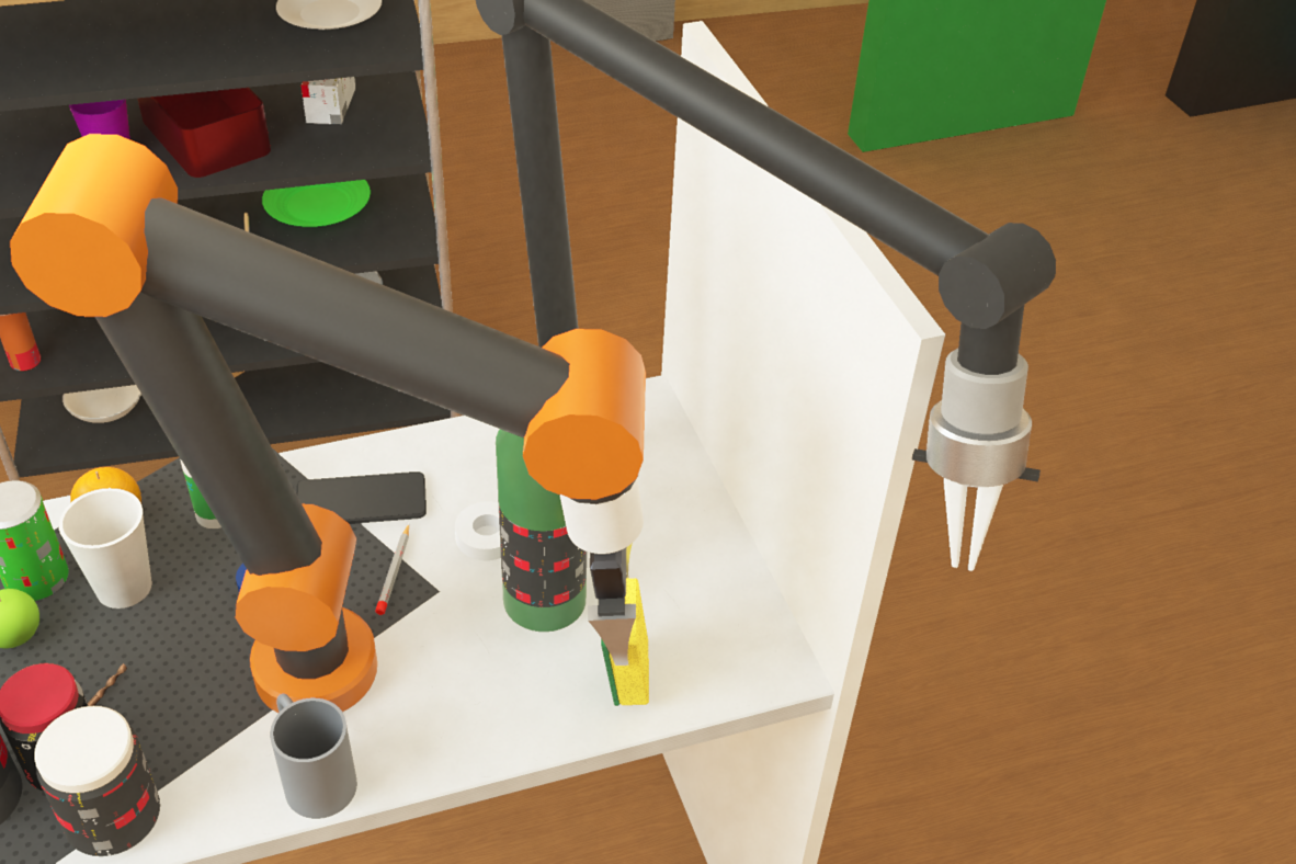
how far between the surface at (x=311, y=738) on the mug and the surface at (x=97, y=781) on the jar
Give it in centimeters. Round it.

20 centimetres.

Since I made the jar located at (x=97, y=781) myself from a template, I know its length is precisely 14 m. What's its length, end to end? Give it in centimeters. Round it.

I think there's been a mix-up: it looks like 14 centimetres, not 14 m.

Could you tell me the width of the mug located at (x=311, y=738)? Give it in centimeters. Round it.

6 centimetres.

